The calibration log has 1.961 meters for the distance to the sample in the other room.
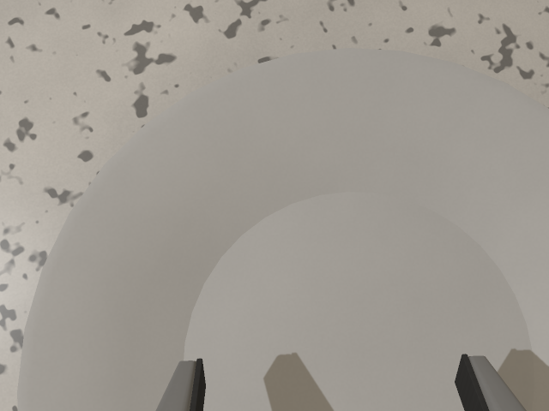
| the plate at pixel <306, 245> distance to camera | 0.16 meters |
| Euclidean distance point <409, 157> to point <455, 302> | 0.045 meters |
